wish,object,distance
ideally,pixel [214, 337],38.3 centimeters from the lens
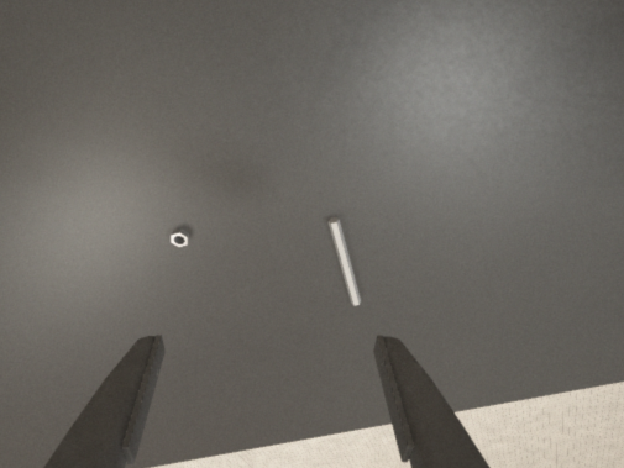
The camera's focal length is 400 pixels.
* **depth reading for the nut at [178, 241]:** 23.8 centimeters
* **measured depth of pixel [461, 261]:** 26.1 centimeters
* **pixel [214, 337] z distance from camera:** 29.7 centimeters
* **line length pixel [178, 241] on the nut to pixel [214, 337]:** 9.6 centimeters
